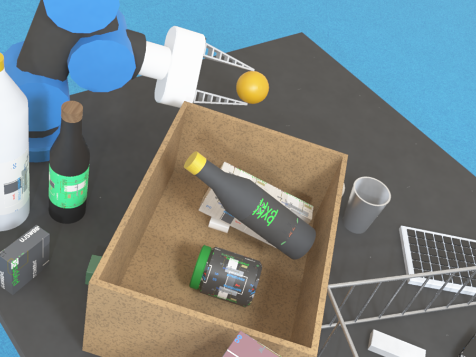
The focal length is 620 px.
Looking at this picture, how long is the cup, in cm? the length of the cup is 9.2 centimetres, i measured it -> 9.2 centimetres
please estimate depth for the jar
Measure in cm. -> ~81.1 centimetres
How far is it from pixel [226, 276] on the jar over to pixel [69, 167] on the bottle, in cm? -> ~25 centimetres
